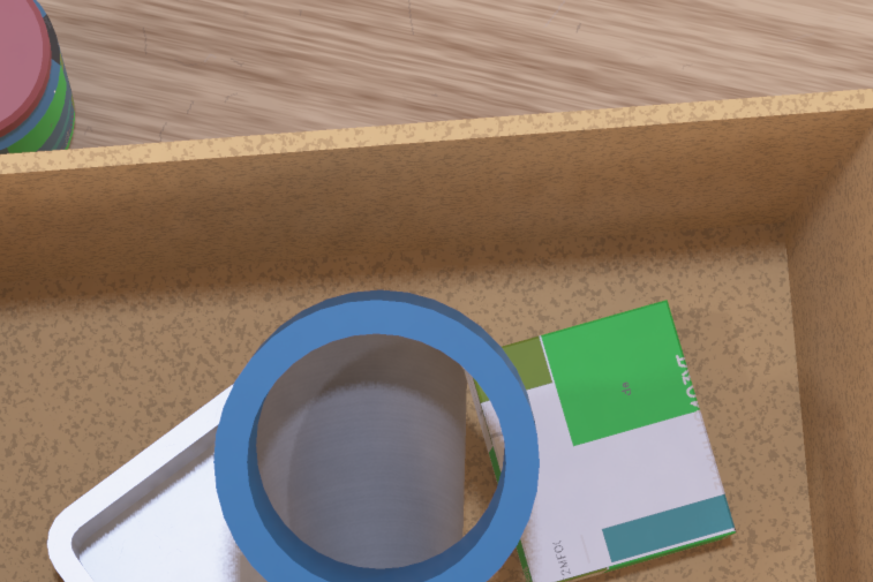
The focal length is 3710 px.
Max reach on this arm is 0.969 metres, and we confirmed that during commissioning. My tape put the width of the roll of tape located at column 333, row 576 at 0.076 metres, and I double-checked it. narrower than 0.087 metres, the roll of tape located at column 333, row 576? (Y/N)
Y
